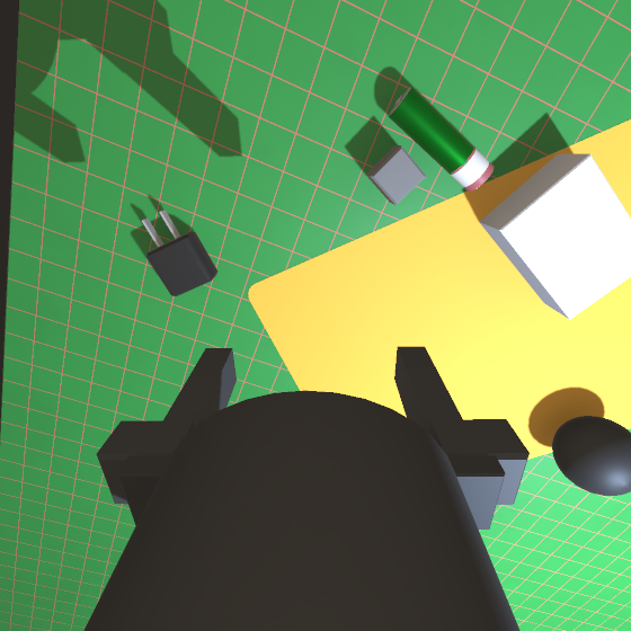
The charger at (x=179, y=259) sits 22 cm from the camera.
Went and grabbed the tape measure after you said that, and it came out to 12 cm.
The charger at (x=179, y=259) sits 12 cm from the camera.
